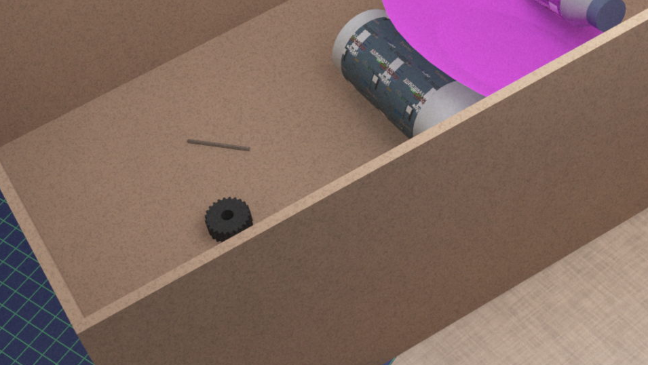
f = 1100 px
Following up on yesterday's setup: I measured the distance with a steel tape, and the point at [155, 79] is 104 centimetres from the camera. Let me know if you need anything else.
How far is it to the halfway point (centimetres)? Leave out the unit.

52

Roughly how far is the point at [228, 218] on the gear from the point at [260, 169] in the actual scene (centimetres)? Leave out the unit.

5.9

